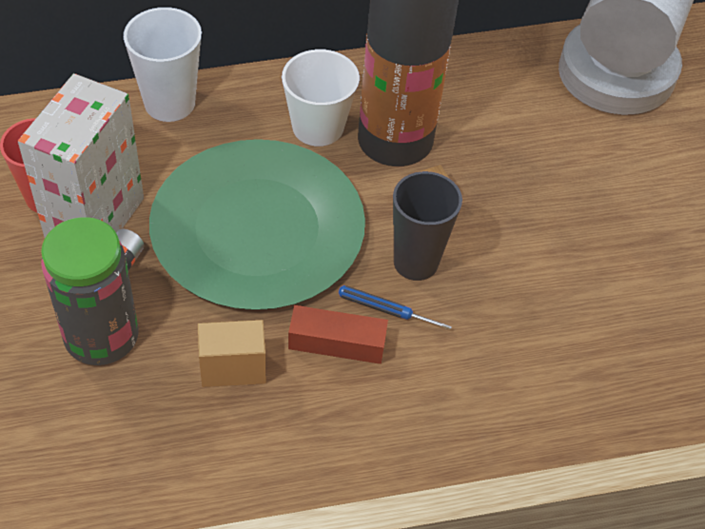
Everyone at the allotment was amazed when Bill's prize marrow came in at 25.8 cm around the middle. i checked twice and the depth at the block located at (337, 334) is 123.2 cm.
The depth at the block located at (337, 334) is 123.2 cm.
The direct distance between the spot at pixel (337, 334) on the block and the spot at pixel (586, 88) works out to 50.4 cm.
